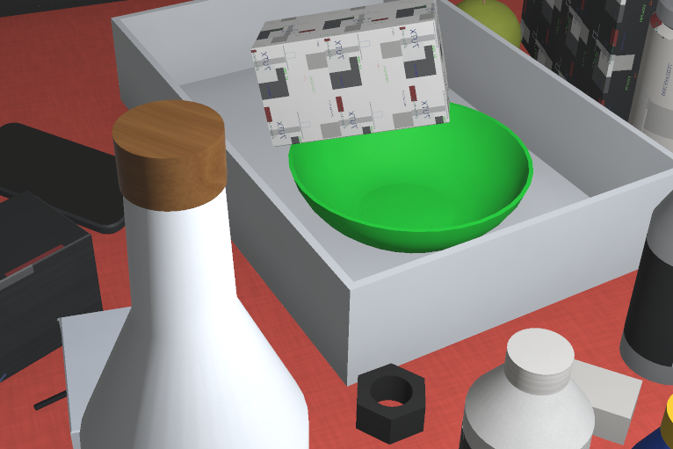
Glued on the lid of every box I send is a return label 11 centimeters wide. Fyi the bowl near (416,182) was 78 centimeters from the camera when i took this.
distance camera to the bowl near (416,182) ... 78 centimeters
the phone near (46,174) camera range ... 78 centimeters
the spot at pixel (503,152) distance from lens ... 76 centimeters
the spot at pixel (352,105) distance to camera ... 71 centimeters
